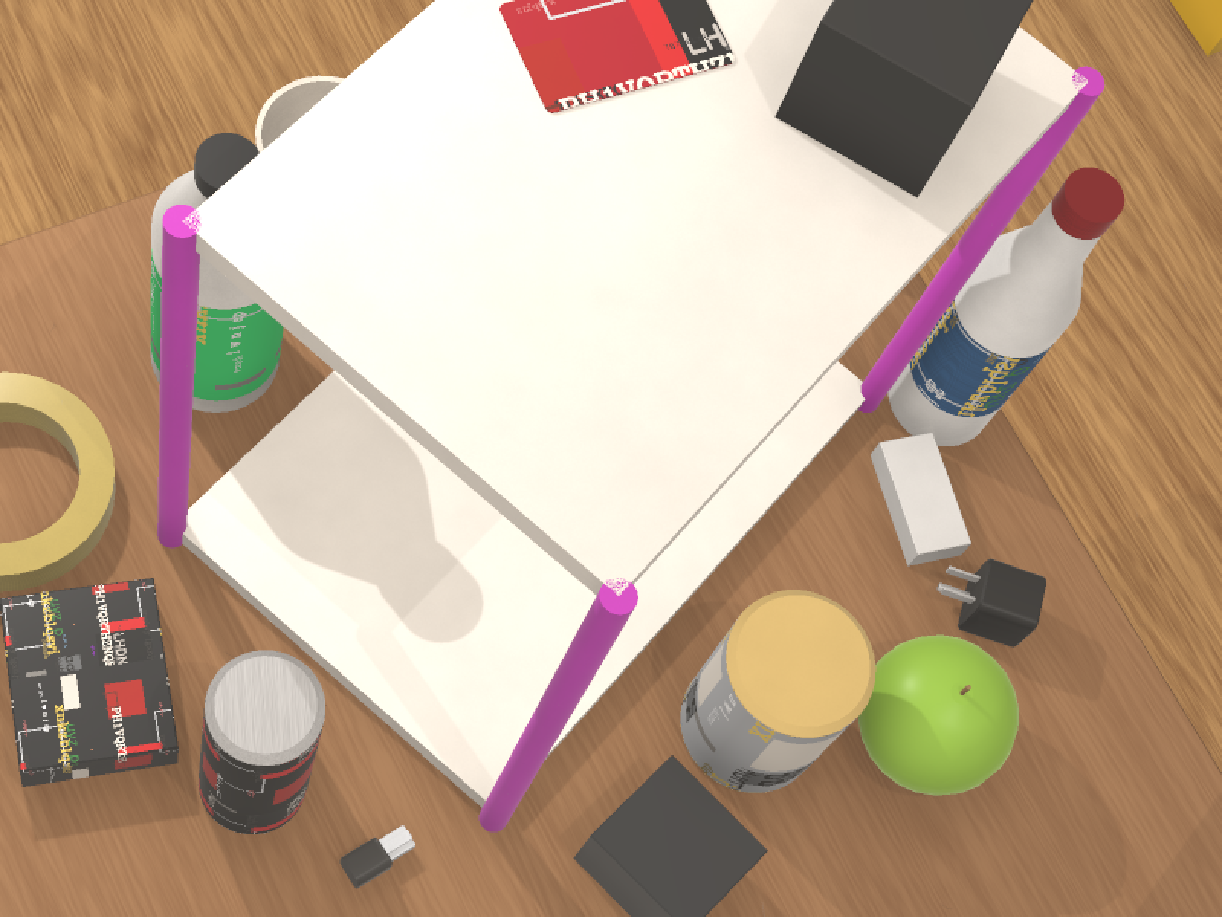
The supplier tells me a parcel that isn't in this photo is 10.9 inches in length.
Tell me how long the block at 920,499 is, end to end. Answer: ~2.8 inches
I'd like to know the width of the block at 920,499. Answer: ~1.4 inches
